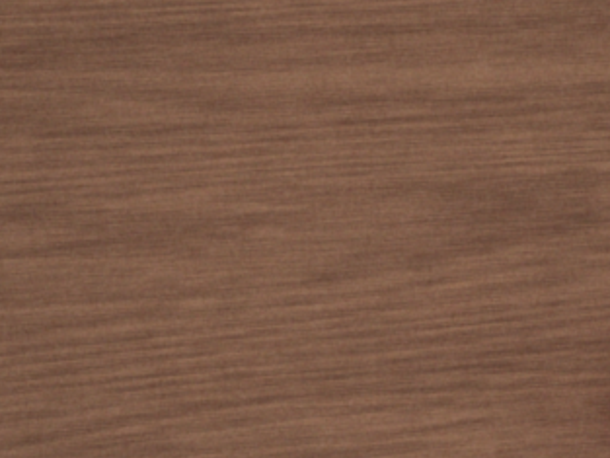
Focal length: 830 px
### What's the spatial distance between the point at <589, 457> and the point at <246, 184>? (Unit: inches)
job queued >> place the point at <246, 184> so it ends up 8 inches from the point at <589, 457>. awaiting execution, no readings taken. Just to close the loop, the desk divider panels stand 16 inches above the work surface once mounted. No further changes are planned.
5 inches.

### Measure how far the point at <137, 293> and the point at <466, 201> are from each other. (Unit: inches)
4 inches.

